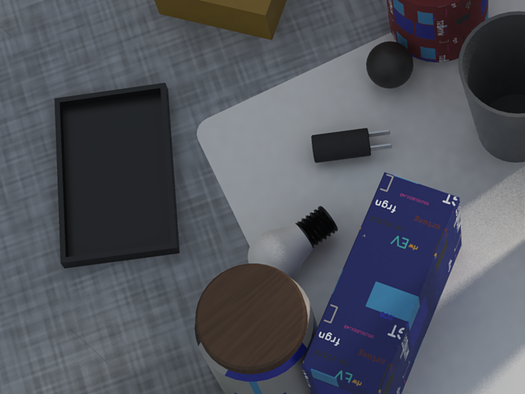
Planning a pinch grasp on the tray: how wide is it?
Approximately 10 centimeters
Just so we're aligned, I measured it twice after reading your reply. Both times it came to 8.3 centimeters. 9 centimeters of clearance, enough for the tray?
Yes
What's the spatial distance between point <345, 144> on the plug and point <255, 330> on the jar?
Approximately 18.1 centimeters
